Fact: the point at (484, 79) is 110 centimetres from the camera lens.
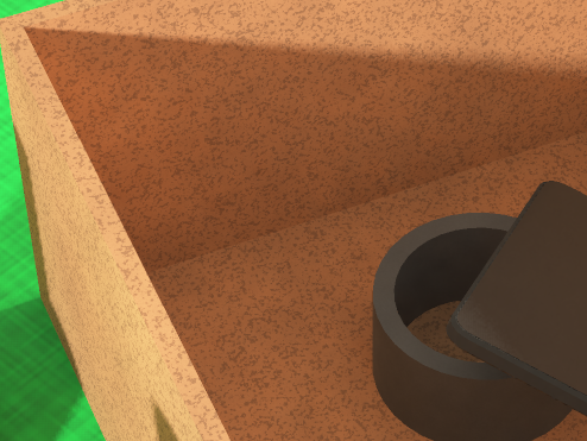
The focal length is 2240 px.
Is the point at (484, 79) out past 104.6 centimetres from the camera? yes
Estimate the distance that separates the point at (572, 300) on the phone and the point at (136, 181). 21.5 centimetres
